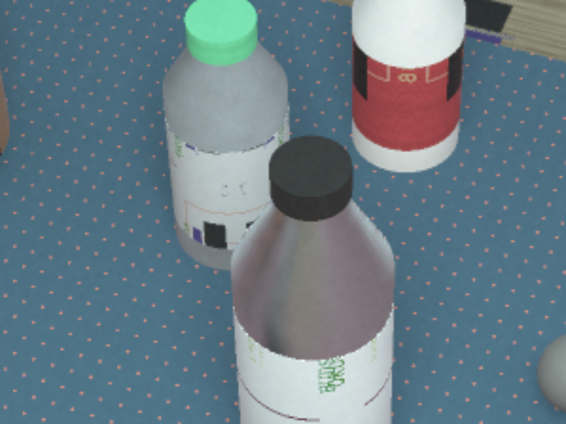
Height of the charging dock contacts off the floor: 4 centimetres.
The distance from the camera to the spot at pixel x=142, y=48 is 104 centimetres.
